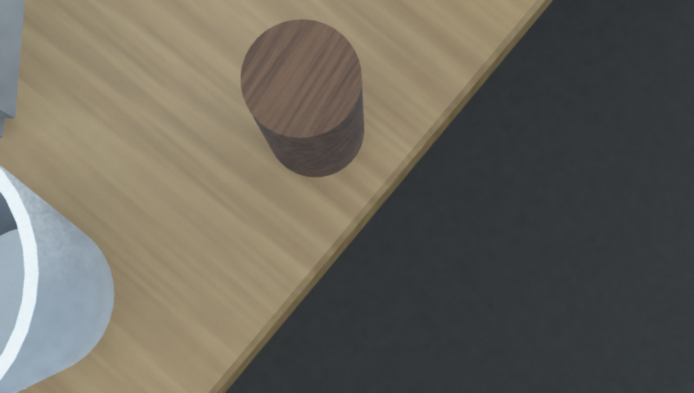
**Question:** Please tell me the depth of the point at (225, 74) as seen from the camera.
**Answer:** about 336mm

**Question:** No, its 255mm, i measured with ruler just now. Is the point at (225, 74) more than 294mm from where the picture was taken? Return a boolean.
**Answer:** false

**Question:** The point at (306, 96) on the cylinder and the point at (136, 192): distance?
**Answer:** about 70mm

